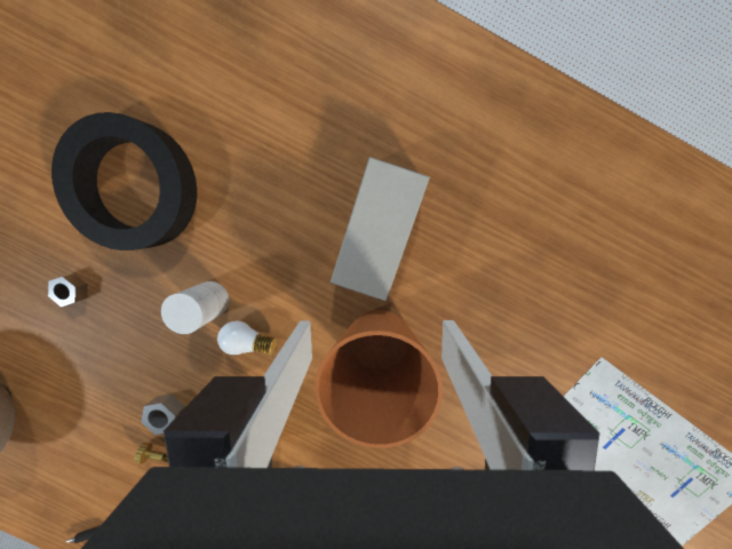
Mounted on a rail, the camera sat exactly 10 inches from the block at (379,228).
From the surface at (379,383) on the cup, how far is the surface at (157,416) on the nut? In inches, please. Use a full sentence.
Measured point to point, the surface at (379,383) on the cup and the surface at (157,416) on the nut are 9.3 inches apart.

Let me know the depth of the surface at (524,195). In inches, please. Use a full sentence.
The camera sees the surface at (524,195) at a depth of 11.1 inches.

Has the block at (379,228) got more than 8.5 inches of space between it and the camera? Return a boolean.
True

